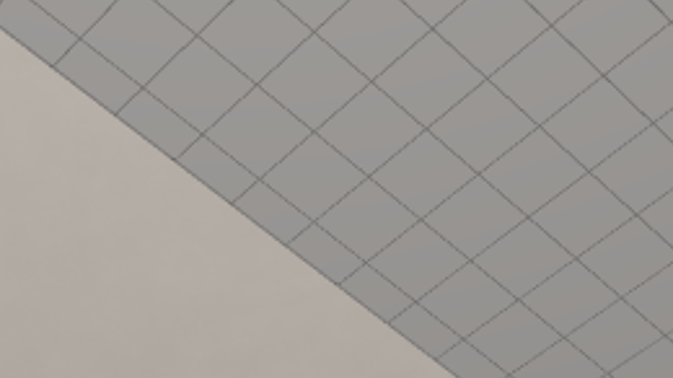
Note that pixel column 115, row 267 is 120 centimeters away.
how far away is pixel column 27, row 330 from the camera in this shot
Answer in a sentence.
The range from the camera to pixel column 27, row 330 is 124 centimeters.

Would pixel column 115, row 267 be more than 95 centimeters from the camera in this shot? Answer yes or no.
yes

